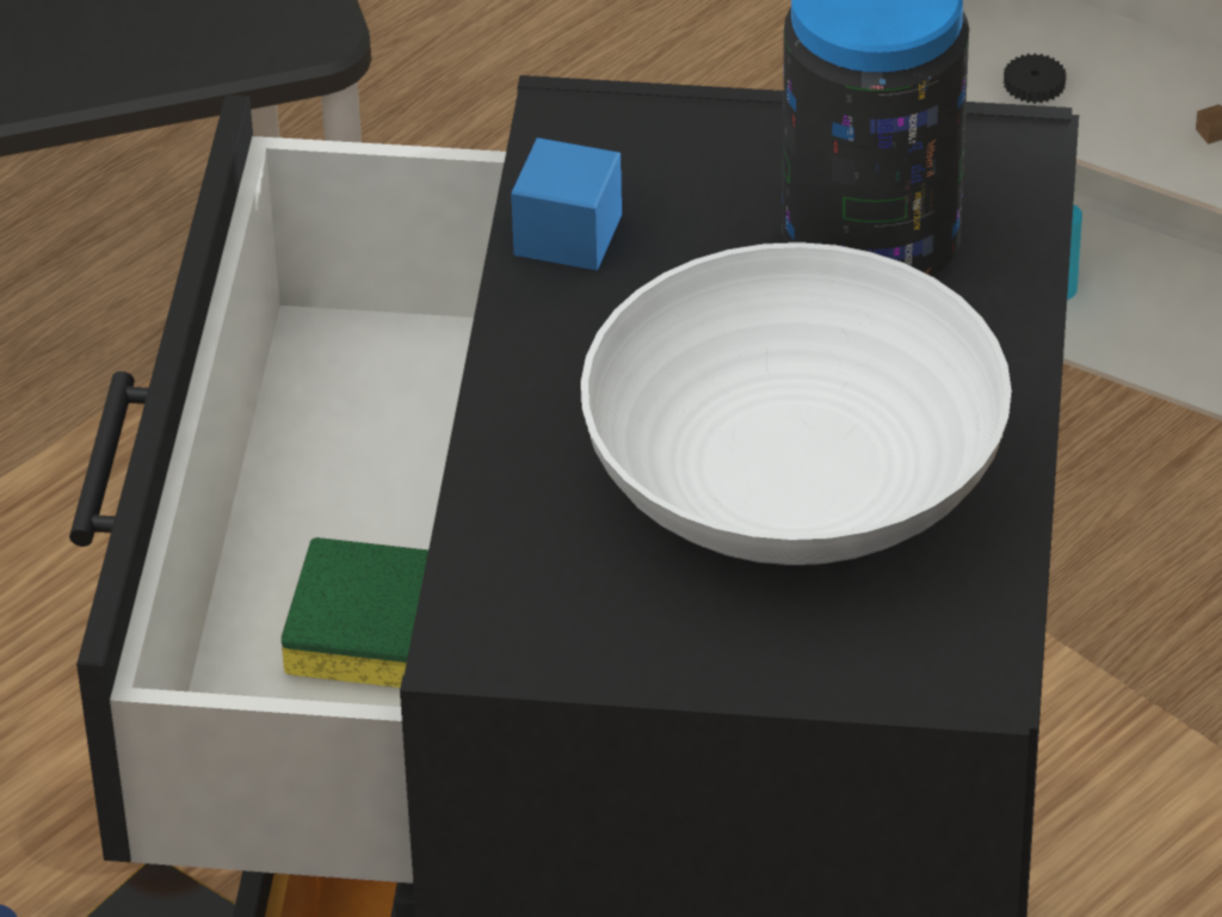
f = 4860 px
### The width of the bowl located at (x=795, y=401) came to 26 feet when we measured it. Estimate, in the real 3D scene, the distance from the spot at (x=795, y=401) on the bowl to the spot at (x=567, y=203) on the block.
0.5 feet

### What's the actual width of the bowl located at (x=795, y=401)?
It looks closer to 0.6 feet, so I'd double-check that 26 feet.

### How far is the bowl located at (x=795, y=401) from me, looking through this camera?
7 feet

